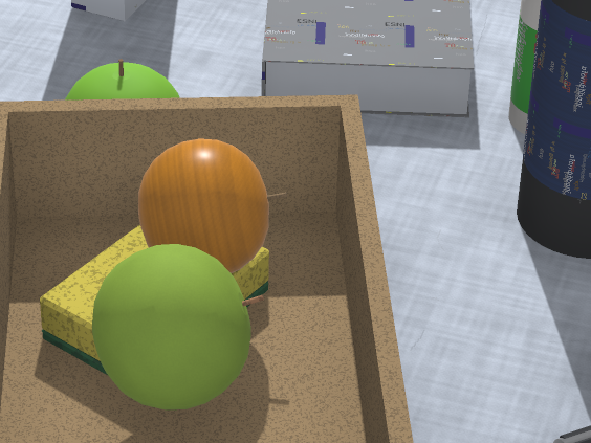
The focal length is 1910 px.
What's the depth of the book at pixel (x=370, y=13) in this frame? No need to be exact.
119 centimeters.

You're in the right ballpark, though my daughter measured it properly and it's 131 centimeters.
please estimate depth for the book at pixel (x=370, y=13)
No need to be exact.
131 centimeters.

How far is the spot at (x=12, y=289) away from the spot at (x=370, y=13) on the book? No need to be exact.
34 centimeters.

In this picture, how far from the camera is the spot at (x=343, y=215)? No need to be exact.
114 centimeters.

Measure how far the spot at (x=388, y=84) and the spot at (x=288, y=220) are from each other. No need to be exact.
14 centimeters.

